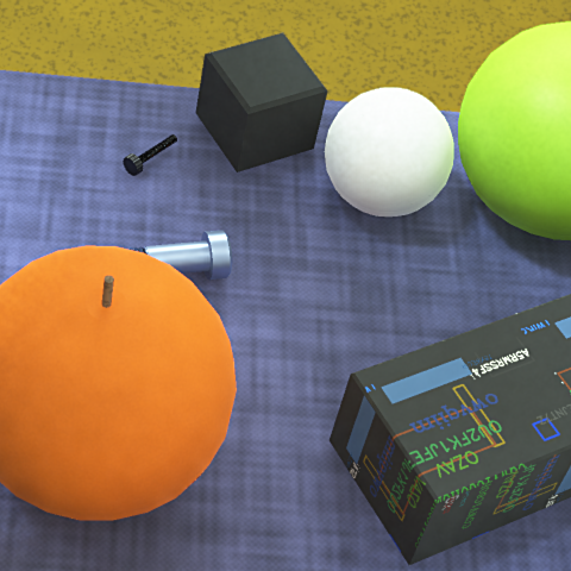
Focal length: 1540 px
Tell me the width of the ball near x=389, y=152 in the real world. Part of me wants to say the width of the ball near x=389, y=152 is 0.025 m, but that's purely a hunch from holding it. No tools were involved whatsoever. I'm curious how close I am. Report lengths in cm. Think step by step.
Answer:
Distance from the camera ≈ 50.2 cm
Opposite edges: (325, 152), (453, 152)
Apparent span = 453 − 325 = 128 px
True span = distance from the camera × apparent span / focal length = 50.2 × 128 / 1540 = 4.2 cm
